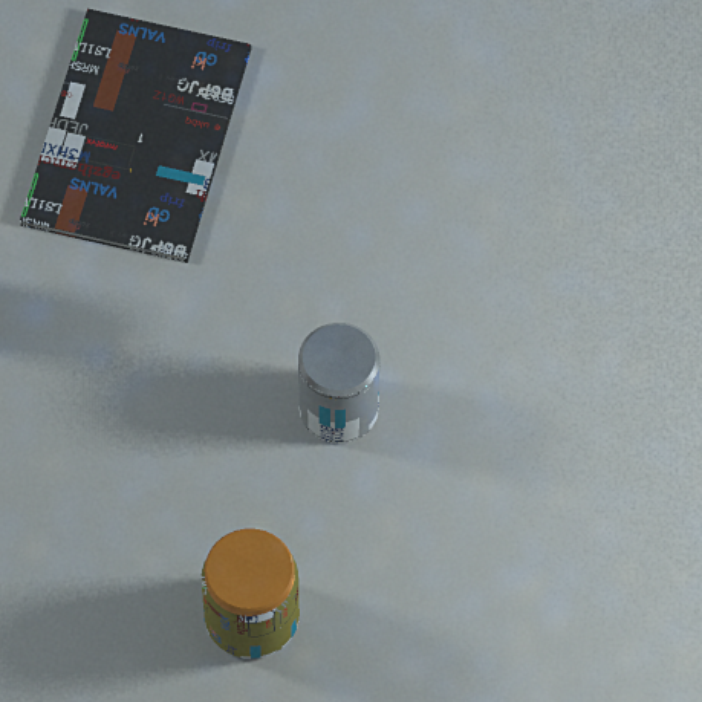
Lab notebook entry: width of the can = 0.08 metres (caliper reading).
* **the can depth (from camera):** 4 metres
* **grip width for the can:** 0.08 metres
